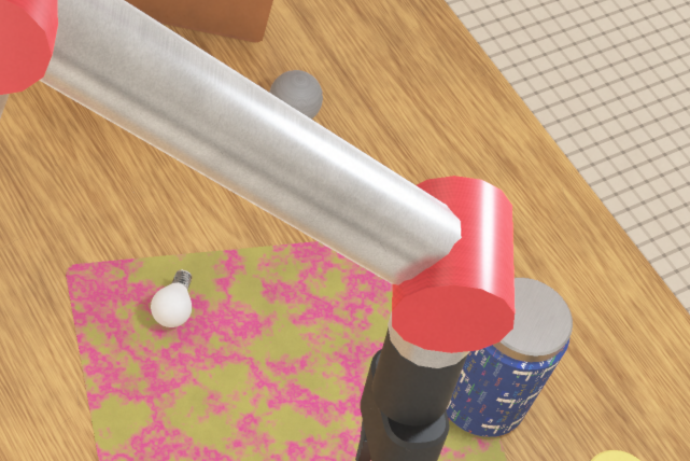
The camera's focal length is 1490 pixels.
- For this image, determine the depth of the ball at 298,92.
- 1.547 metres
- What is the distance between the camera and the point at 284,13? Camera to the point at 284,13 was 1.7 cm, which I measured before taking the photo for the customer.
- I think there's been a mix-up: it looks like 1.681 metres, not 1.7 cm.
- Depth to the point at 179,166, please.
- 1.528 metres
